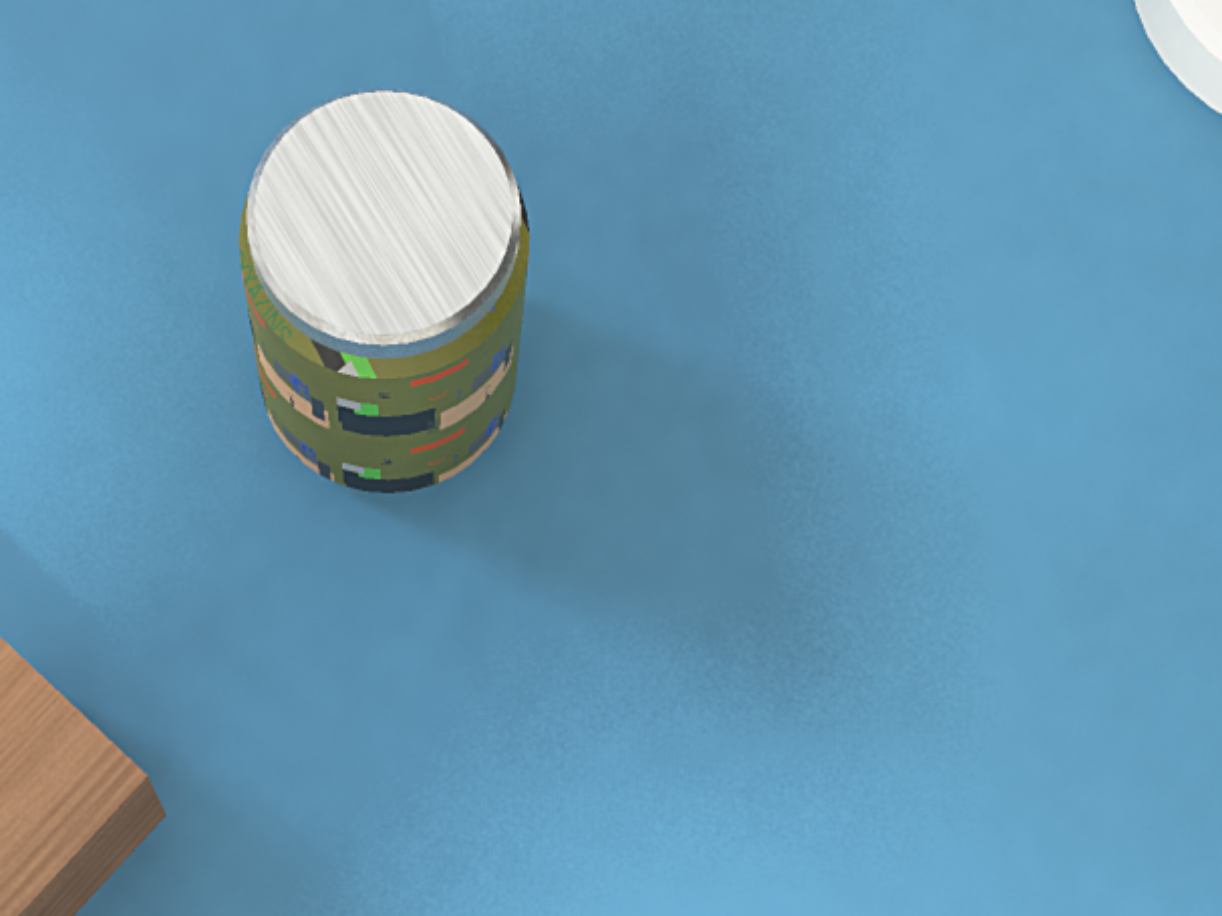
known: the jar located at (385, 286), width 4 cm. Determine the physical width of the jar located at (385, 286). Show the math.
Actual span ≈ 4.0 cm (as stated)
No estimate is needed, so the answer is 4.0 cm.
